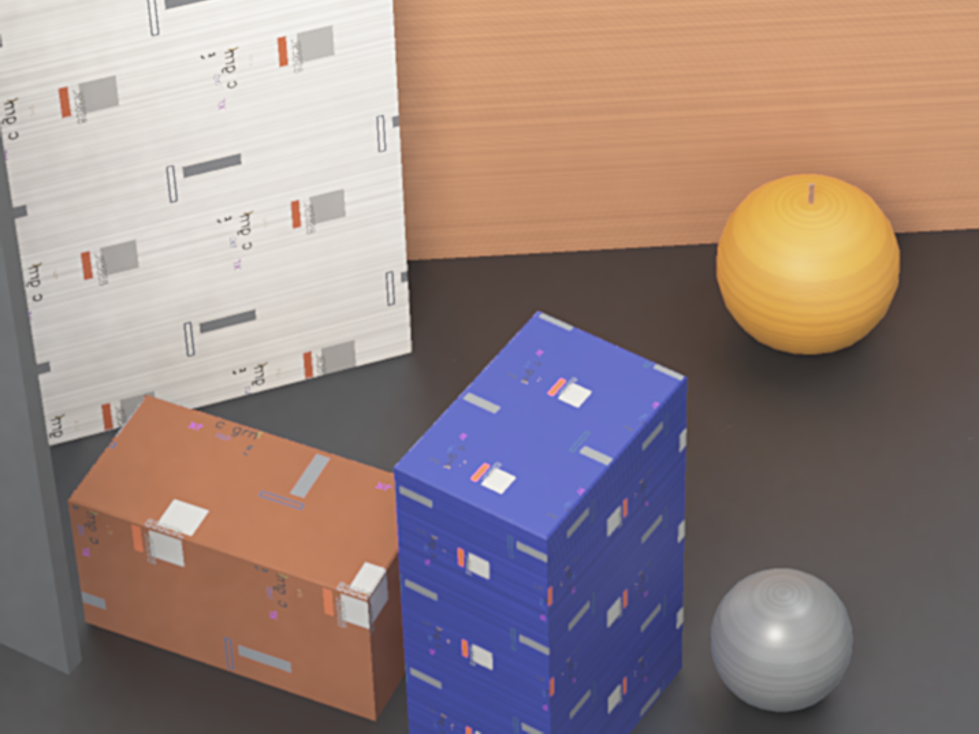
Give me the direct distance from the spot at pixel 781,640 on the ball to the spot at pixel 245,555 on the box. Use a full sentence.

The distance from the spot at pixel 781,640 on the ball to the spot at pixel 245,555 on the box is 0.21 metres.

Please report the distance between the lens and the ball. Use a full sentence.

The z-distance from the camera to the ball is 1.46 metres.

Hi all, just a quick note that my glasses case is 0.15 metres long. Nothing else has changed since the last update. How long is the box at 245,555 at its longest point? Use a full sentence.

Along its longest axis, the box at 245,555 measures 0.14 metres.

